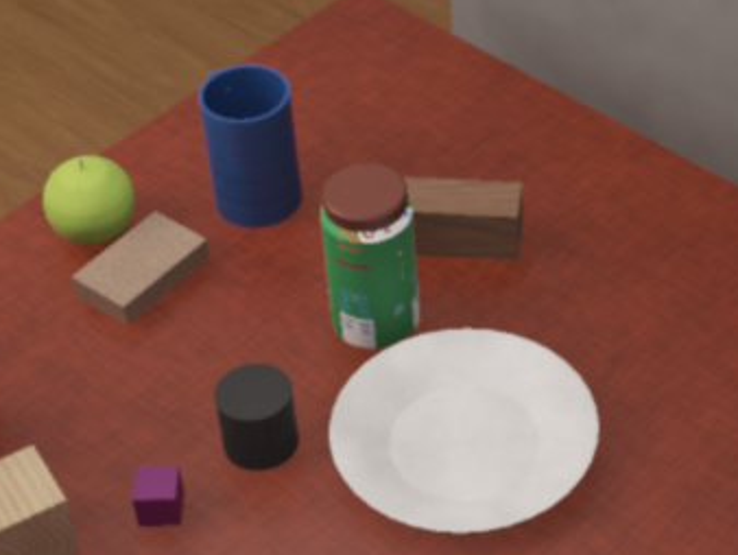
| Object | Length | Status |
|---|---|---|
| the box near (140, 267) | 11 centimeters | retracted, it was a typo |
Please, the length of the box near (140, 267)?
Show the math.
Depth: about 146.0 cm
Opposite edges: (95, 304), (187, 229)
Span in the image = sqrt((187 - 95)^2 + (304 - 229)^2) = 119 px
Focal length: about 1980 px
Real span = depth * span in the image / focal length = 146.0 * 119 / 1980 = 8.8 cm
